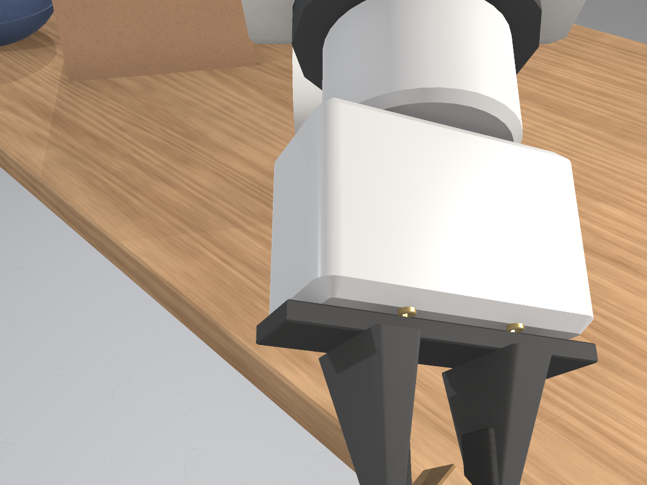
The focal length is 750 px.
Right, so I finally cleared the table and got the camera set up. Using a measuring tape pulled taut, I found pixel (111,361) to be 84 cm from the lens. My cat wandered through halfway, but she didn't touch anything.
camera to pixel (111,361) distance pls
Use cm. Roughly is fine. 84
